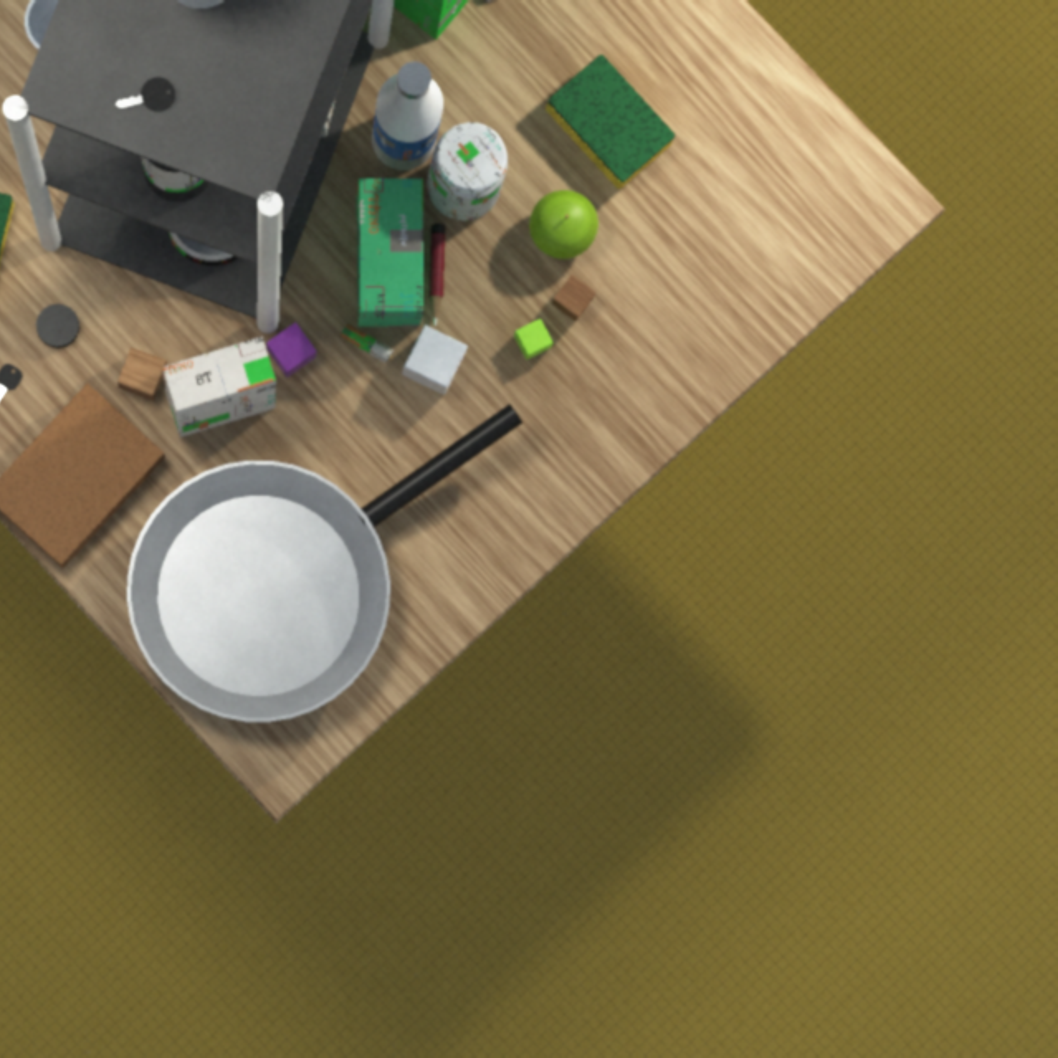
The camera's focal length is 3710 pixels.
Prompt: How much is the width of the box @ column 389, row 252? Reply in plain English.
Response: Edge to edge, the box @ column 389, row 252 spans 0.06 metres.

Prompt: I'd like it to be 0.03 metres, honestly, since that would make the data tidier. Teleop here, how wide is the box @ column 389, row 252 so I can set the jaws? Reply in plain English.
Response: The span of the box @ column 389, row 252 from edge to edge is 0.06 metres.

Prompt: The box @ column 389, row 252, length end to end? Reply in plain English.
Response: The longest visible dimension of the box @ column 389, row 252 is 0.13 metres.

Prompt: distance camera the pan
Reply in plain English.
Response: Along the camera's viewing axis, the pan is 3.43 metres out.

